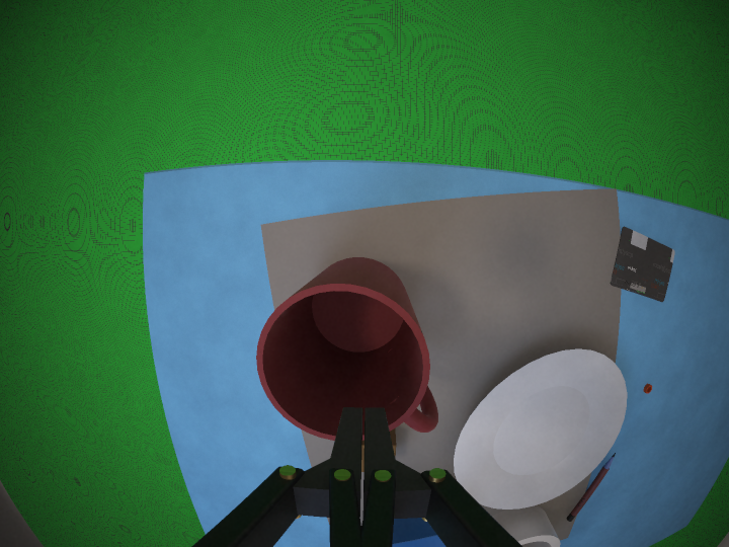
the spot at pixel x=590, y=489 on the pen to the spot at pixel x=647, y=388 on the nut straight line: 0.14 metres.
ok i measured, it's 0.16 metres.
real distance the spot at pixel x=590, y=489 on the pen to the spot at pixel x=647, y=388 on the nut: 0.16 metres.
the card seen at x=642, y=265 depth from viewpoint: 0.27 metres.
